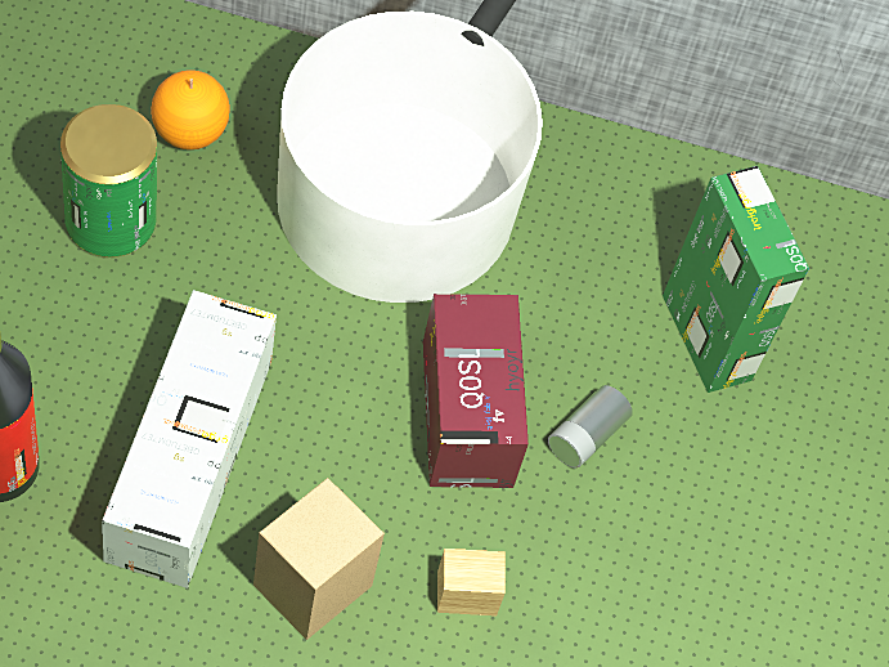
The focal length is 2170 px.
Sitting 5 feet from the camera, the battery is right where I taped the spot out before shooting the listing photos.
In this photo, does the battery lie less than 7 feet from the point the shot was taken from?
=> Yes.
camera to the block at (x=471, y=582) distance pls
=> Approx. 5 feet.
